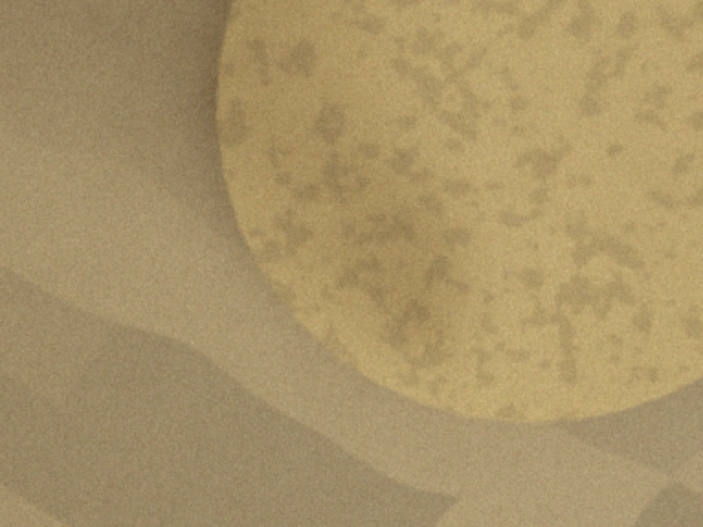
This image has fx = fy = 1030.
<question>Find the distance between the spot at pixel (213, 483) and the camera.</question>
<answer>I'd say 0.172 m.</answer>
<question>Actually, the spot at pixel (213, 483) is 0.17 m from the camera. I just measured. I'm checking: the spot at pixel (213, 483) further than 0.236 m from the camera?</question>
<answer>No.</answer>
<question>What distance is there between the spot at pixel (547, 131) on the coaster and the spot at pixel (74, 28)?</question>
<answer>It comes to 0.067 m.</answer>
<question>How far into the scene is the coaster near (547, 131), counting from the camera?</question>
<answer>It's 0.144 m away.</answer>
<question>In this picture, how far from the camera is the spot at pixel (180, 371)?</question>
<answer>The depth is 0.164 m.</answer>
